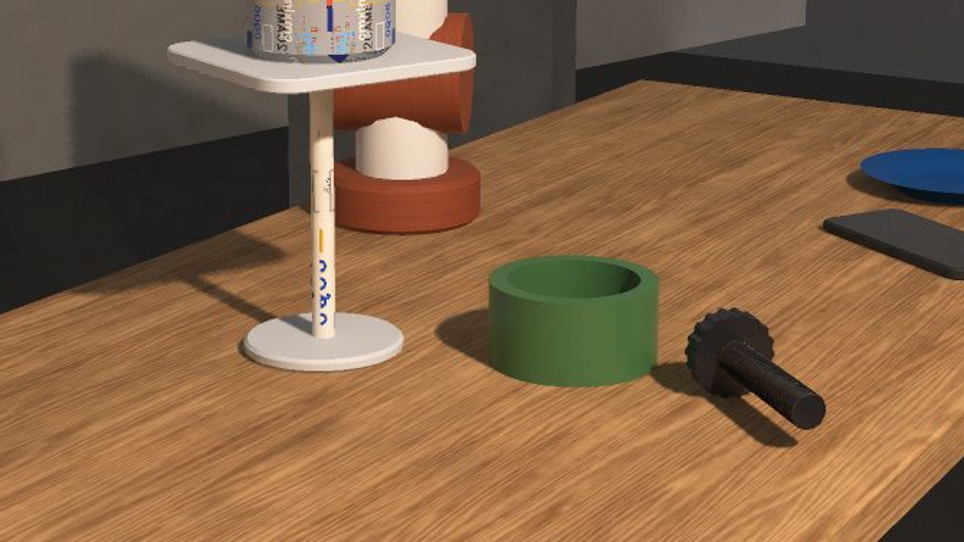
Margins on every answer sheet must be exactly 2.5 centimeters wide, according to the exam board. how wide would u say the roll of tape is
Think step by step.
Depth ≈ 120.4 cm
Endpoints: (488, 321), (658, 321)
Apparent size = 658 − 488 = 170 px
Focal length ≈ 2150 px
Physical size = depth × apparent size / focal length = 120.4 × 170 / 2150 = 9.5 cm
